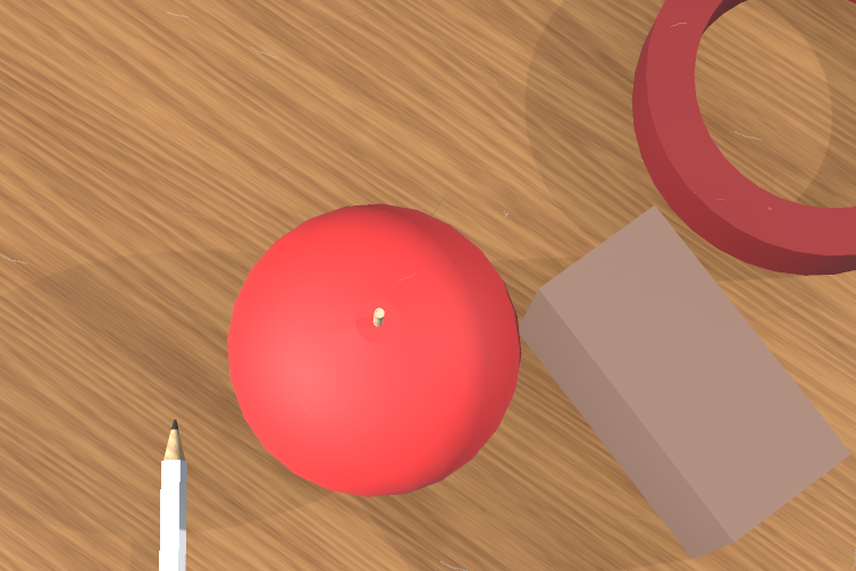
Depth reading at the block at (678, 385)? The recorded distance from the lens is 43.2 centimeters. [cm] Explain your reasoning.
Depth = 43.2 cm (as stated)
No estimate is needed, so the answer is 43.2 cm.
